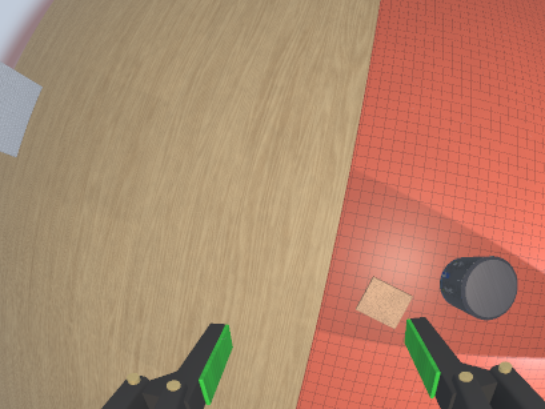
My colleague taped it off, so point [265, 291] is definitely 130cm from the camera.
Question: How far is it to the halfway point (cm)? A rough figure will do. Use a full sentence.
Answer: It works out to 65cm.

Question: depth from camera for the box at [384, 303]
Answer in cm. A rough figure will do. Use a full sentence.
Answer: Relative to the camera, the box at [384, 303] sits at a depth of 40cm.

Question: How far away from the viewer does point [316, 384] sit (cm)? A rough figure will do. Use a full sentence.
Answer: The camera depth at point [316, 384] is 43cm.

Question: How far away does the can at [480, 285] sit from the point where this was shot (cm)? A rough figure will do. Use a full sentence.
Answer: The camera is separated from the can at [480, 285] by 29cm.

